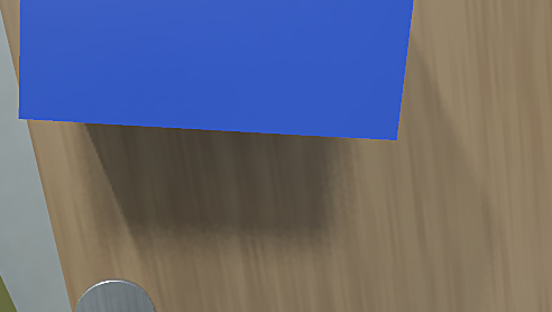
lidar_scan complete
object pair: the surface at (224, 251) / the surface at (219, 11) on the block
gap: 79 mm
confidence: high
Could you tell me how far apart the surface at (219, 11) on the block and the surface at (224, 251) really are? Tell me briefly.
79 mm
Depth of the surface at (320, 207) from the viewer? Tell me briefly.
157 mm.
